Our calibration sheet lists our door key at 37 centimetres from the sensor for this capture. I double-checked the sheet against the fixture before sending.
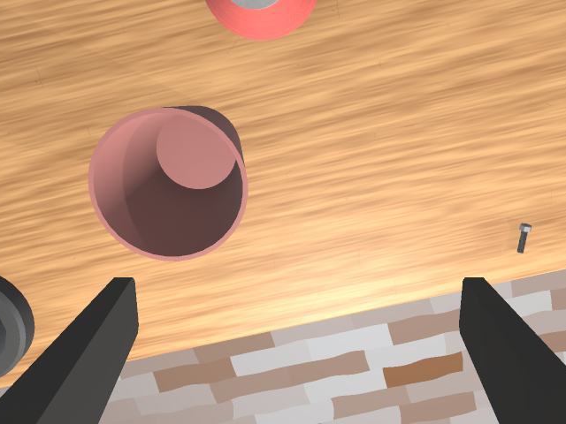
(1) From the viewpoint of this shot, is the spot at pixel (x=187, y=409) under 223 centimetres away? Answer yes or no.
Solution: Yes
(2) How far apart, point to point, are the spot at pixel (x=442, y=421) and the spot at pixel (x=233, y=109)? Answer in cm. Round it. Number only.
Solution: 127
